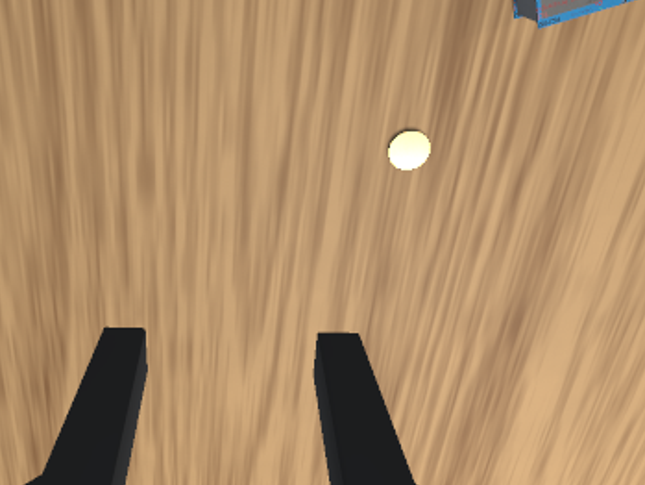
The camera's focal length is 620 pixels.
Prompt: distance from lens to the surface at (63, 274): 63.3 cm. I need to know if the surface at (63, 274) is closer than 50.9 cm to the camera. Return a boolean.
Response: False

